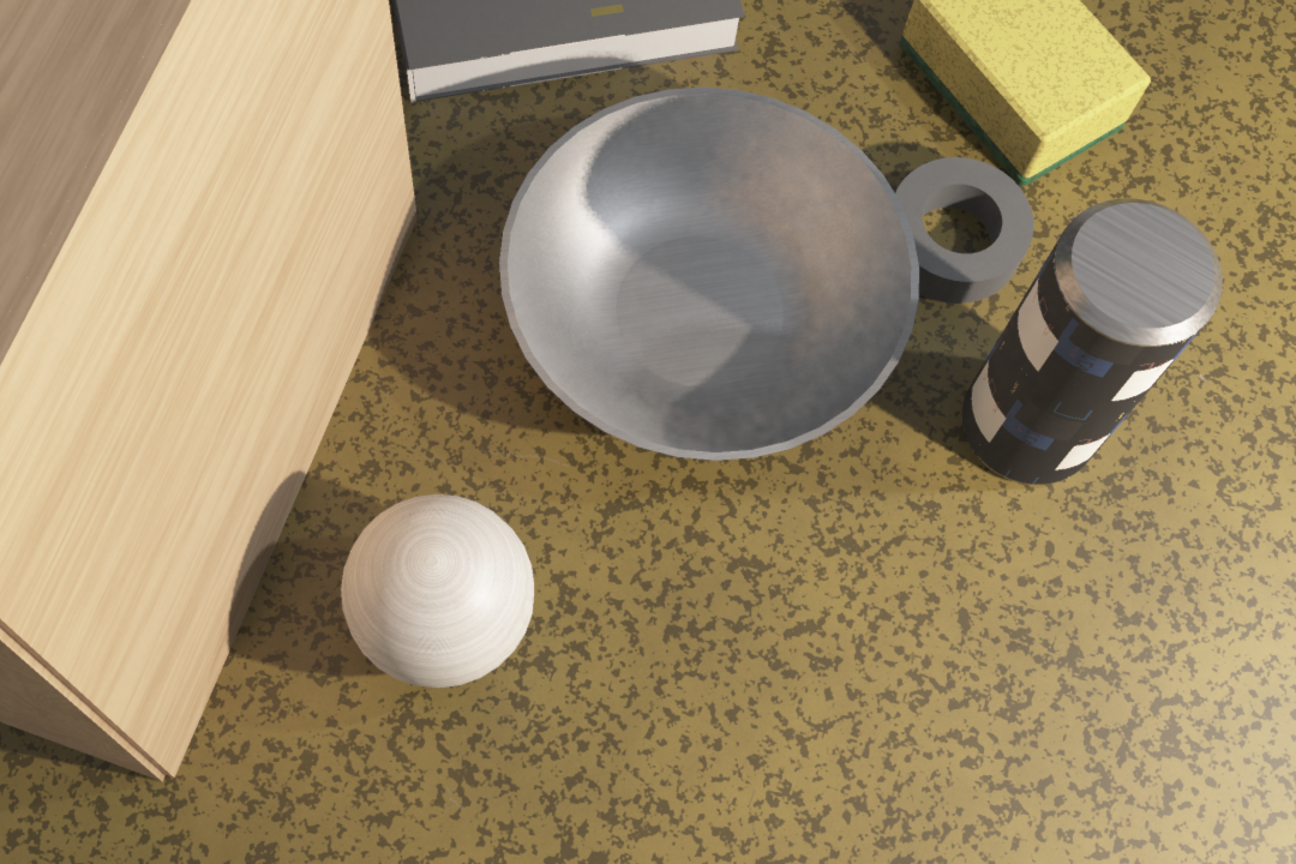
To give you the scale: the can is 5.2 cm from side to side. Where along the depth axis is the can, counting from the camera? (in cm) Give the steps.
True size = 5.2 cm, as given
Endpoints: (1027, 291), (1146, 392)
Size in pixels = √((1146 − 1027)² + (392 − 291)²) = 156 px
Focal length ≈ 1660 px
Depth = focal length × true size ÷ size in pixels = 1660 × 5.2 ÷ 156 = 55.3 cm
